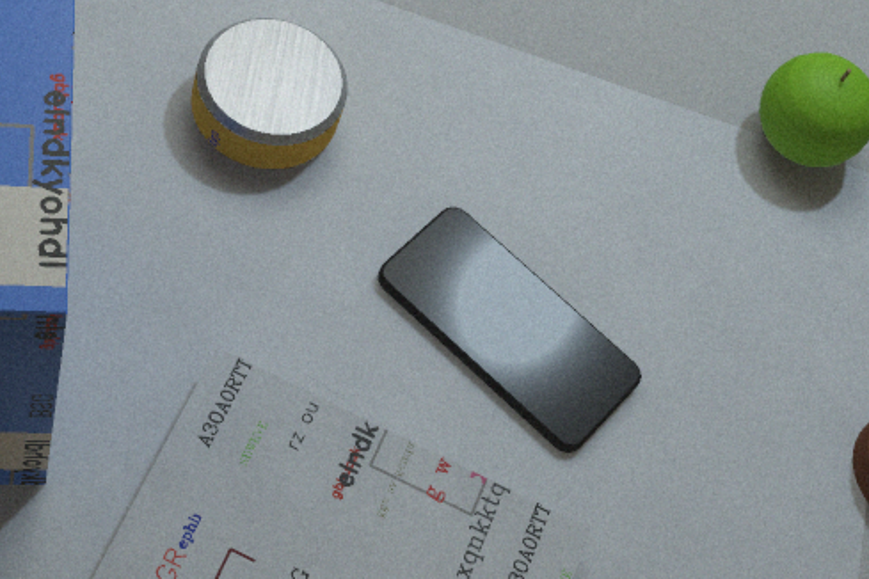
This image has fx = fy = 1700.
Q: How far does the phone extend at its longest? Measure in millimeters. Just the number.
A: 142
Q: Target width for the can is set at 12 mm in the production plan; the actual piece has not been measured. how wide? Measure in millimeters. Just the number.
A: 84
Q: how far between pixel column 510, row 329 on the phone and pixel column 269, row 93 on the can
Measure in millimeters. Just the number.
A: 184
